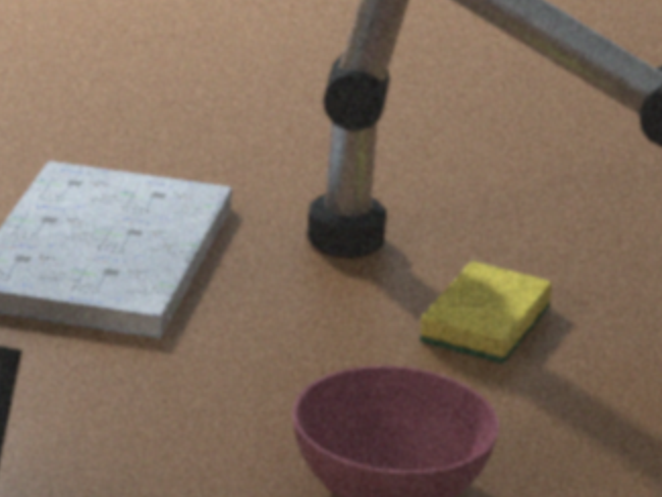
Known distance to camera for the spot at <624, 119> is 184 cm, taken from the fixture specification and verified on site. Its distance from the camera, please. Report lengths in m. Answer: 1.84 meters
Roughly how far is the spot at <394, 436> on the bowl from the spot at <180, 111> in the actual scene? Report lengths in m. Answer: 0.49 meters
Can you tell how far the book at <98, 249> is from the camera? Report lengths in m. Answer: 1.56 meters
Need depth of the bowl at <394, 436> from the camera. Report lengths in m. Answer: 1.39 meters
